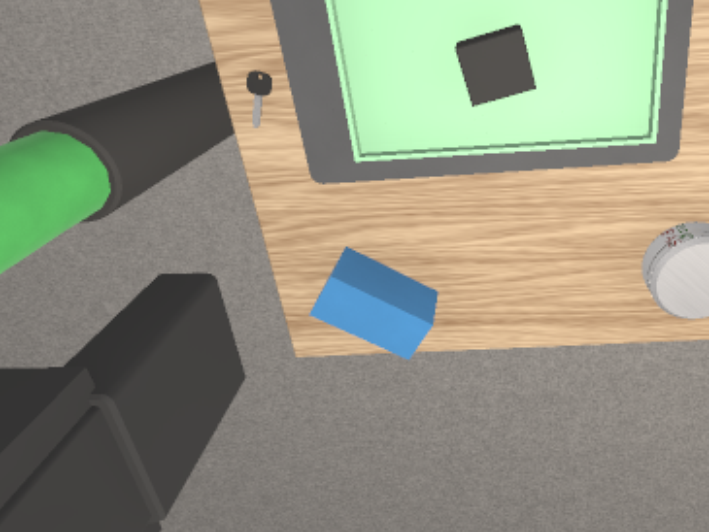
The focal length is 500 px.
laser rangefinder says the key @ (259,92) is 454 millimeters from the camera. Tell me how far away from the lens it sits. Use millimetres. 454 millimeters.
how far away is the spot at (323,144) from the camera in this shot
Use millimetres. 469 millimeters.
